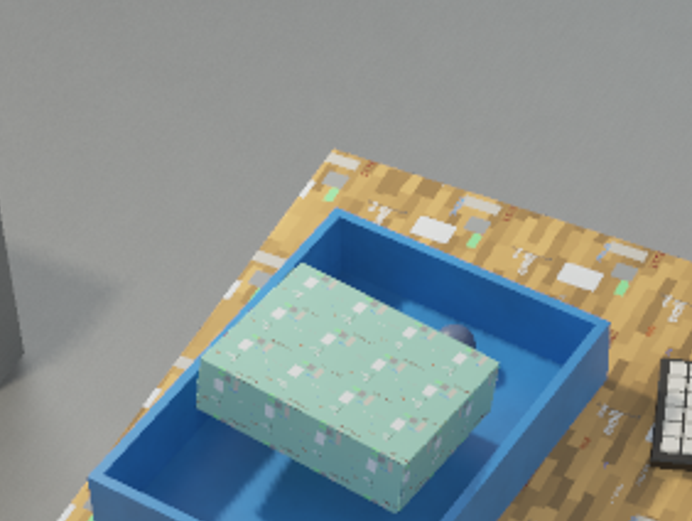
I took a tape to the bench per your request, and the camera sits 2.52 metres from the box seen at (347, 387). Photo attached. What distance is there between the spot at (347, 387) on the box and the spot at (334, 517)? approximately 0.13 metres
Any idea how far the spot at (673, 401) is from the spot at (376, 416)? approximately 0.32 metres
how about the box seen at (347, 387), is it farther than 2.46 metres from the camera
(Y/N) Y
